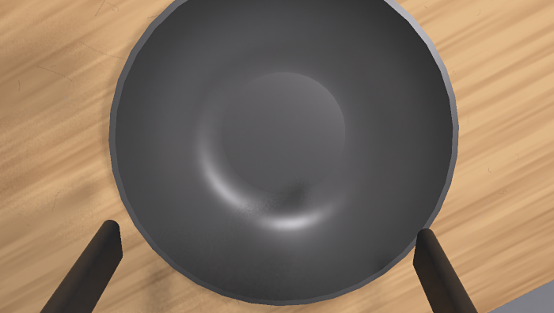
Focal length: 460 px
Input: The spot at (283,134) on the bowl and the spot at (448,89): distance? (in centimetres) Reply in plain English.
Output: Taking depth into account, the spot at (283,134) on the bowl and the spot at (448,89) are 9.1 cm apart.
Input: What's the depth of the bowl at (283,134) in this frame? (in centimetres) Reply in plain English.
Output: The distance from the camera to the bowl at (283,134) is 26.1 cm.
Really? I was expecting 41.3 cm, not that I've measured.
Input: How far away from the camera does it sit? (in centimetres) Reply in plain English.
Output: Measured from the camera, the bowl at (283,134) is 26.1 cm away.
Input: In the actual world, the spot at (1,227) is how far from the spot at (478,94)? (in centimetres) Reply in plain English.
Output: The distance from the spot at (1,227) to the spot at (478,94) is 28.7 cm.
